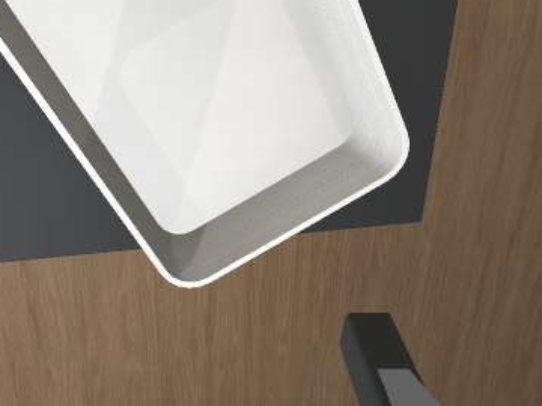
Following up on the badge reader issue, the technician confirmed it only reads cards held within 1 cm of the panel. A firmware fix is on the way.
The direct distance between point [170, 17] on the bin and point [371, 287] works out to 130 cm.
